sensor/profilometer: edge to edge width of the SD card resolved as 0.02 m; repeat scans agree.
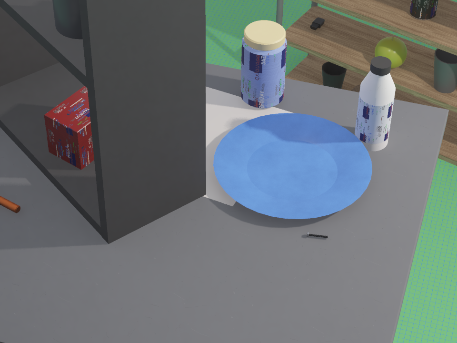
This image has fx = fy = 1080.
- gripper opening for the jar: 0.07 m
